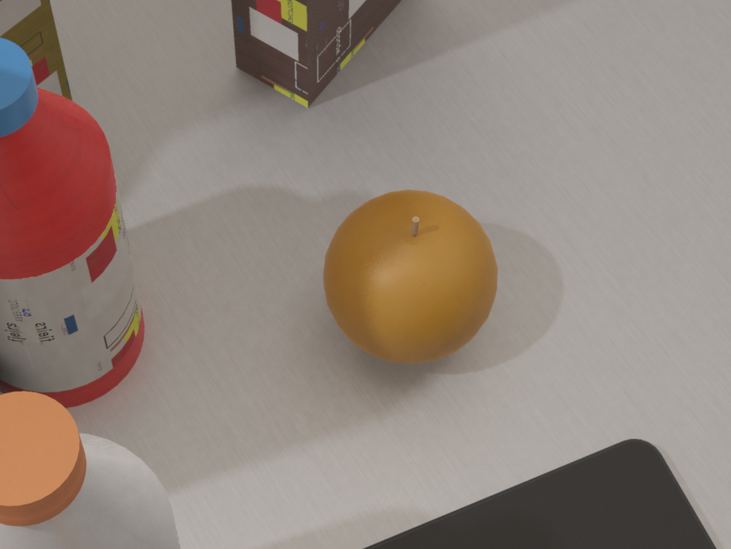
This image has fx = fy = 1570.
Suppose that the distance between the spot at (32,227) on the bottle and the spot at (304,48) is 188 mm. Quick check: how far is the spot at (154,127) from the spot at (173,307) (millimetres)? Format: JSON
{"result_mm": 92}
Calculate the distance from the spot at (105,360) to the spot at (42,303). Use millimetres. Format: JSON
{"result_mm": 61}
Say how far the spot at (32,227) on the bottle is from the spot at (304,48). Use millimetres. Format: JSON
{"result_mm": 188}
